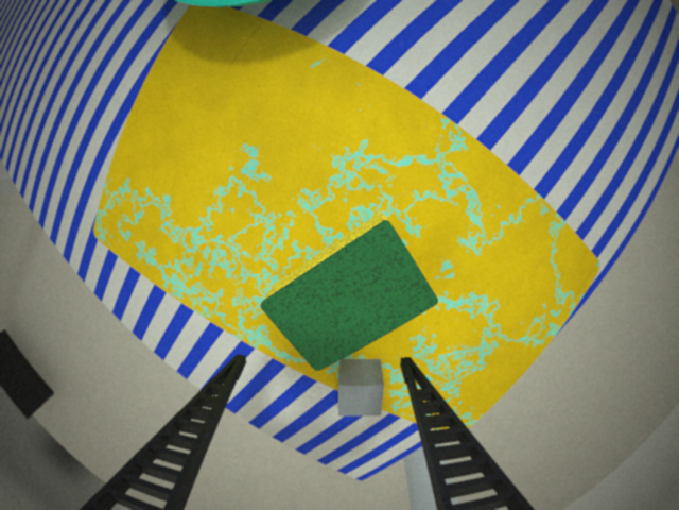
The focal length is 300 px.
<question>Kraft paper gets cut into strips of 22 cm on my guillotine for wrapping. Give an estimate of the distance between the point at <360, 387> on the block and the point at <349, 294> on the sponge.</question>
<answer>The distance is about 7.1 cm.</answer>
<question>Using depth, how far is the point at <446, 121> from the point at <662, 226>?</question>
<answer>About 211.6 cm.</answer>
